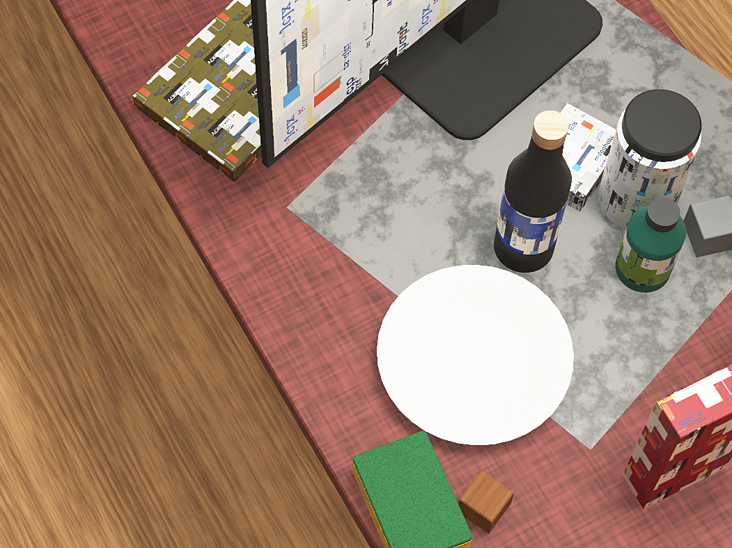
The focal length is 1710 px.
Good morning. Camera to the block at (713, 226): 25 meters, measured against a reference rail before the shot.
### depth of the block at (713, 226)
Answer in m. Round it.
About 1.7 meters, going by the photo. Is 25 meters a typo?

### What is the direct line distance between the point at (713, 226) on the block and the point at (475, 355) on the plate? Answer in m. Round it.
0.3 meters

